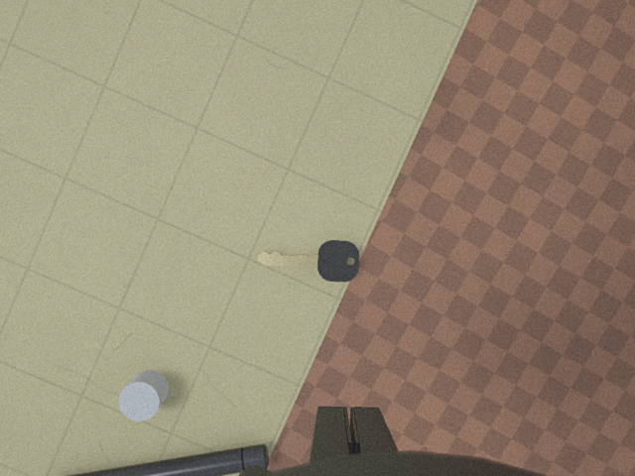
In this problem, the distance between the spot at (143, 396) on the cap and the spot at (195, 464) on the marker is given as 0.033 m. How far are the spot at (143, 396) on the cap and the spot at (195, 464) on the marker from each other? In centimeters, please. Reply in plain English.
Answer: 3.3cm
